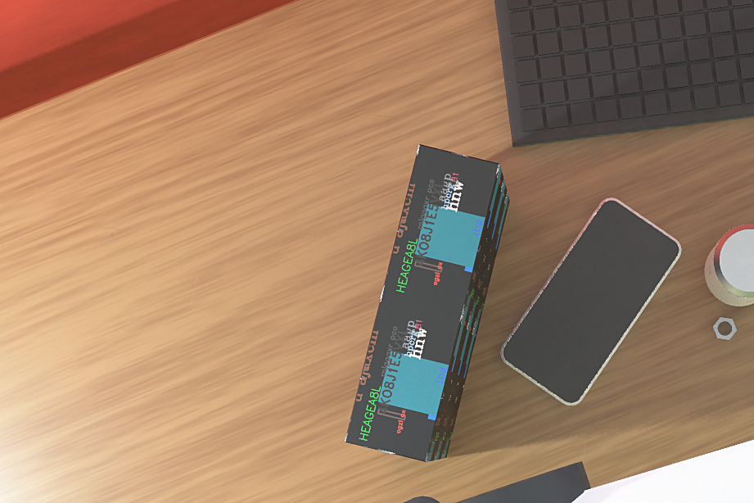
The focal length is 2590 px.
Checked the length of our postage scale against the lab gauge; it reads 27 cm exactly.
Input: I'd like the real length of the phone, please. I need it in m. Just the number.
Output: 0.15
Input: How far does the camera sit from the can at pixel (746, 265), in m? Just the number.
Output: 1.85
